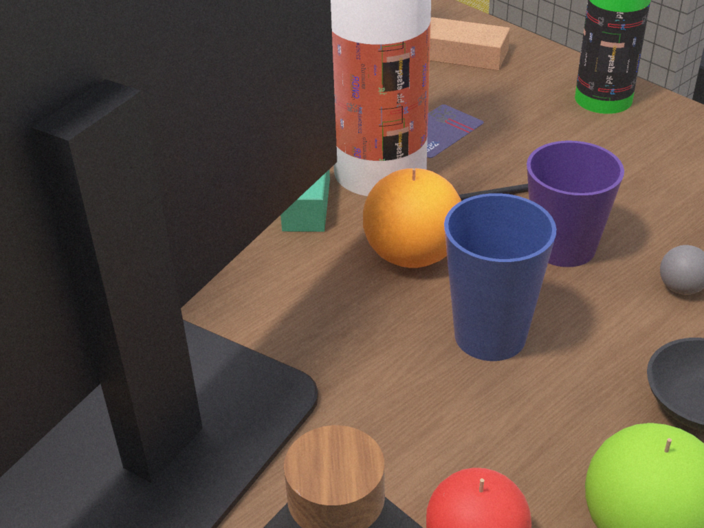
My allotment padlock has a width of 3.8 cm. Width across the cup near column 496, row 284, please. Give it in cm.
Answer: 6.7
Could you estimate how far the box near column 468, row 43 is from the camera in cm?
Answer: 108.9
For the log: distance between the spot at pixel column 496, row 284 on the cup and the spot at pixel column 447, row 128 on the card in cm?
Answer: 34.5
